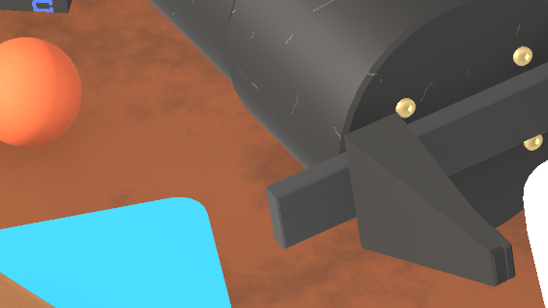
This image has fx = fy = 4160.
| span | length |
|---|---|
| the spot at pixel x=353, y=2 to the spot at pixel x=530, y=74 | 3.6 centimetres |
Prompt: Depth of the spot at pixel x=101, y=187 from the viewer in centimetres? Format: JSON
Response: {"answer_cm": 110.9}

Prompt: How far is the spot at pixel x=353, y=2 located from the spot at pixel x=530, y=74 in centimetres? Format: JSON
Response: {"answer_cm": 3.6}

